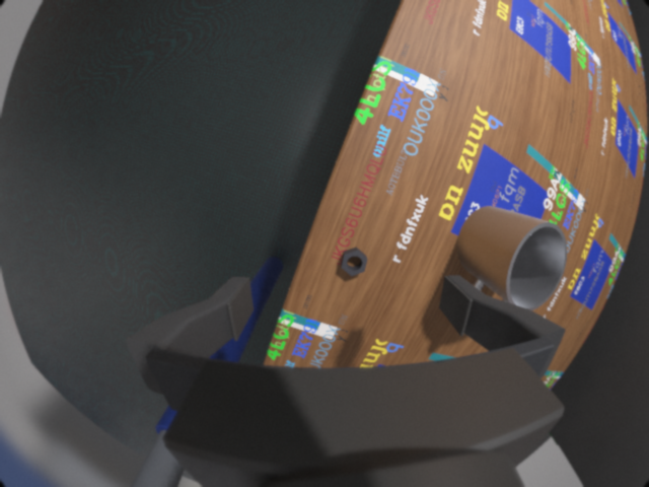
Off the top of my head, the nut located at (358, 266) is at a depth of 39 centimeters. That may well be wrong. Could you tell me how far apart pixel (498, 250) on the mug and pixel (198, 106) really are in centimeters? 128.1 cm
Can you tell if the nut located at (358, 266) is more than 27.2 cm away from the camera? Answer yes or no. no
